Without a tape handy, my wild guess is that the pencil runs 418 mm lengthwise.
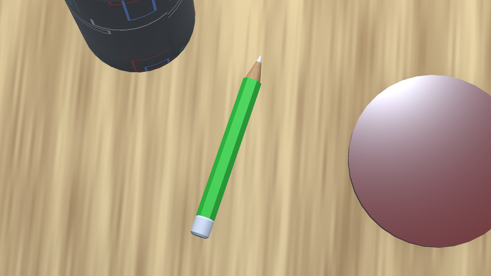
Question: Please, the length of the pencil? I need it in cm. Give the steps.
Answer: Depth ≈ 57.1 cm
Edge pixels: (198, 236), (261, 55)
Apparent span = √((261 - 198)² + (236 - 55)²) = 192 px
Focal length ≈ 1110 px
True span = depth · apparent span / focal length = 57.1 · 192 / 1110 = 9.9 cm
